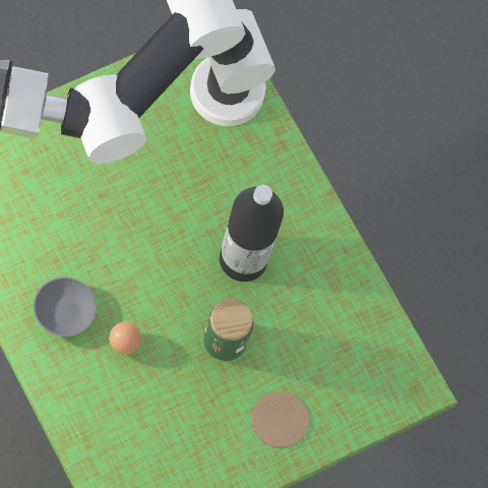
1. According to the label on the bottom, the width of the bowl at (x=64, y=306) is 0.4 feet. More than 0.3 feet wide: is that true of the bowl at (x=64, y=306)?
Yep.
